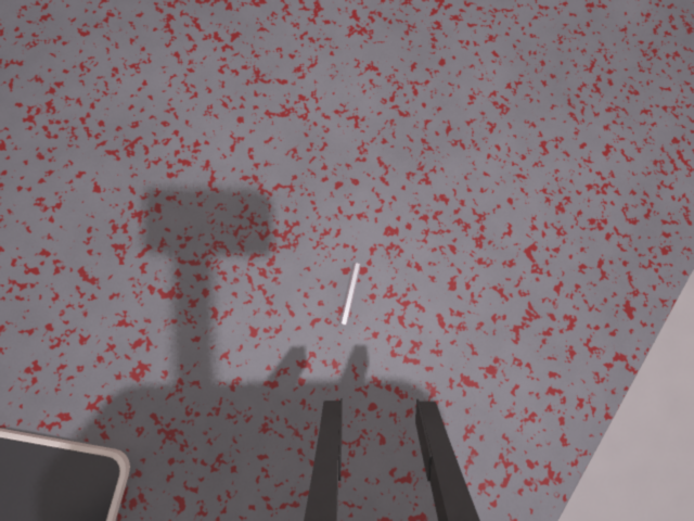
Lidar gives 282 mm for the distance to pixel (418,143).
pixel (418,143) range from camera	282 mm
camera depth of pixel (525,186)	283 mm
